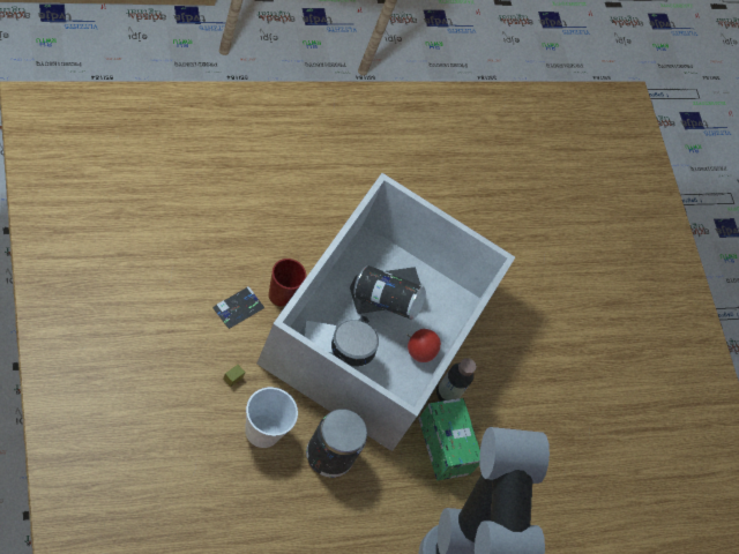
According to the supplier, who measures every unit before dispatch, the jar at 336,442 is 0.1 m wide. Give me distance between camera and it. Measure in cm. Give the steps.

Real span ~ 10.0 cm (from the question)
Edges: (315, 429), (357, 455)
Span in the image = sqrt((357 - 315)**2 + (455 - 429)**2) = 49 px
Focal length ~ 1420 px
Depth = focal length * real span / span in the image = 1420 * 10.0 / 49 = 289.8 cm
